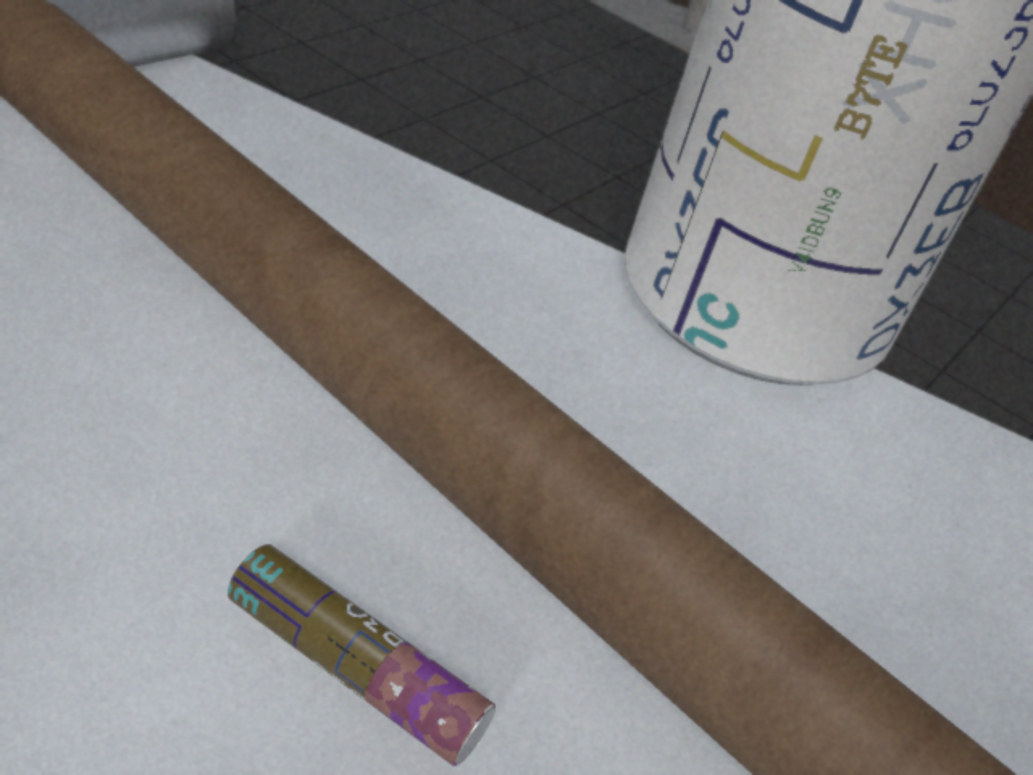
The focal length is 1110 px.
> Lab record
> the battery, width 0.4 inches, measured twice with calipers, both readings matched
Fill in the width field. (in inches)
0.4 inches
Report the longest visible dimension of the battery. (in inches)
1.8 inches
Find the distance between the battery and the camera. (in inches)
6.4 inches
